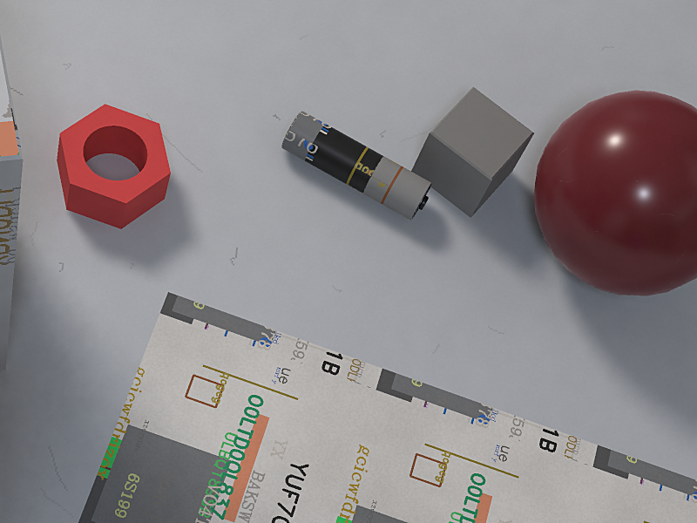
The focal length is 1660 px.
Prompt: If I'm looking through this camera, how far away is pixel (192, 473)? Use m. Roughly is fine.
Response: 0.5 m.

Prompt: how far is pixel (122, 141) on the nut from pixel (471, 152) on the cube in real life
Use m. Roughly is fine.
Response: 0.11 m.

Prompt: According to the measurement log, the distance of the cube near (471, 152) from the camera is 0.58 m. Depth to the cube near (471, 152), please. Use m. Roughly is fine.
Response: 0.58 m.

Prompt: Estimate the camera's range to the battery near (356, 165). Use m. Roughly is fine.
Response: 0.58 m.

